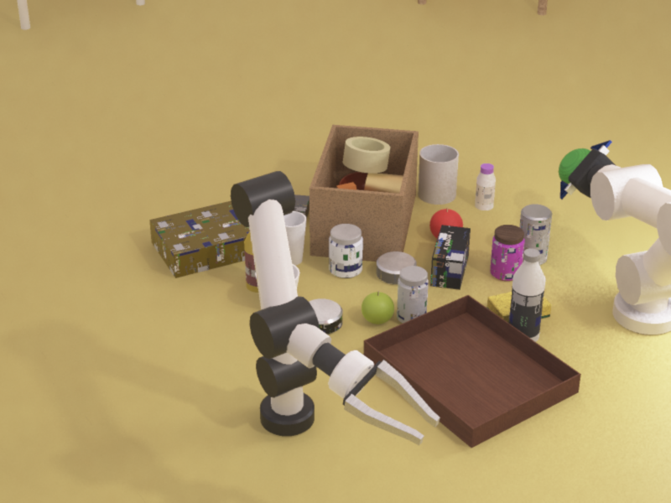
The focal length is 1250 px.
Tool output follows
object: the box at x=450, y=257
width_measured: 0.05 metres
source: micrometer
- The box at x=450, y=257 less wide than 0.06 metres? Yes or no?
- Yes
